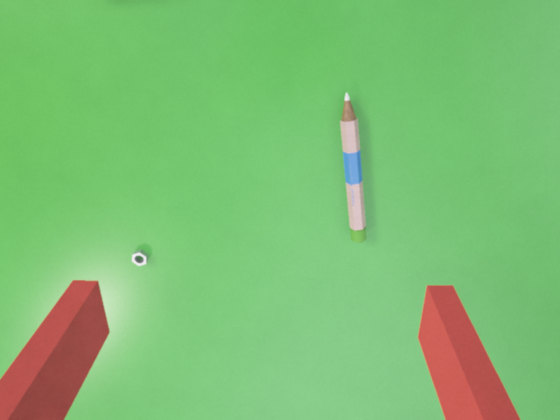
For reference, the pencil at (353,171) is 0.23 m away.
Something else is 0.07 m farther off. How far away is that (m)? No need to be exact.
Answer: 0.3
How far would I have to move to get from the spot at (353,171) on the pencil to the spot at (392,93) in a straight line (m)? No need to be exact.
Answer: 0.04
